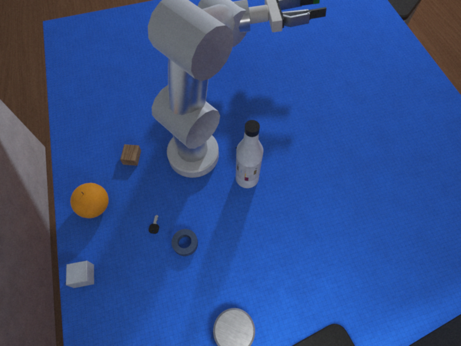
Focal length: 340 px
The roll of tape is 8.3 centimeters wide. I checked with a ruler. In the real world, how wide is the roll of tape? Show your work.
Actual size ~ 8.3 cm (your figure)
So the width is 8.3 cm.
